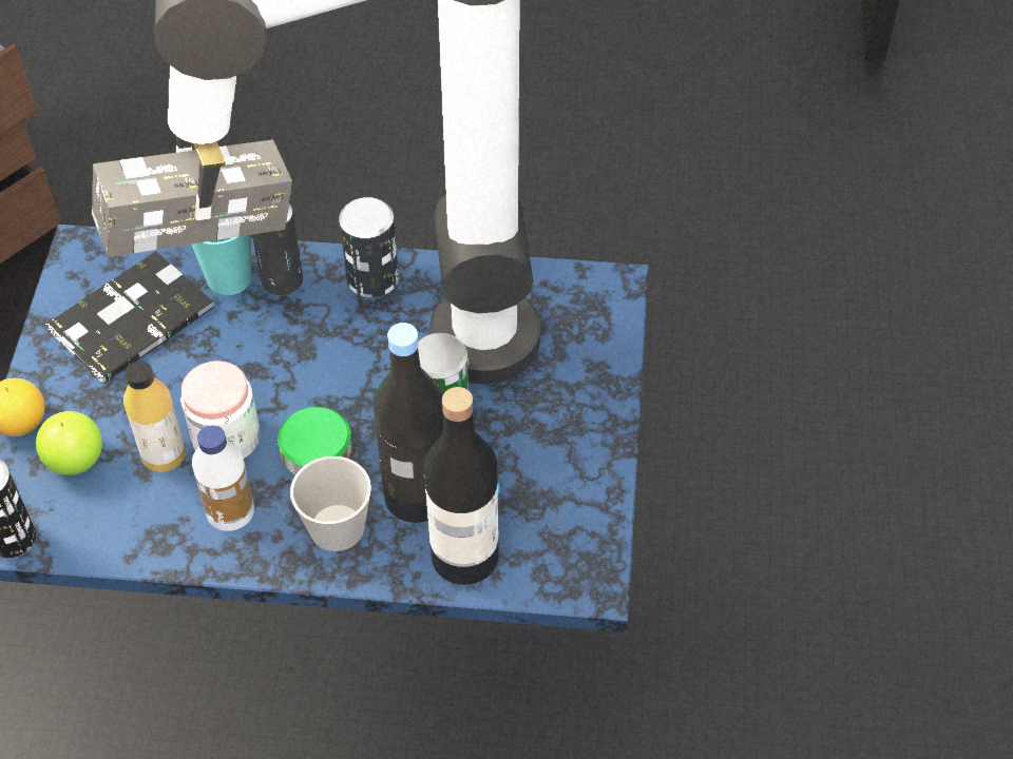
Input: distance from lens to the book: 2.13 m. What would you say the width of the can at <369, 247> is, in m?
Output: 0.07 m.
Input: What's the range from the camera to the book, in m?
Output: 2.13 m.
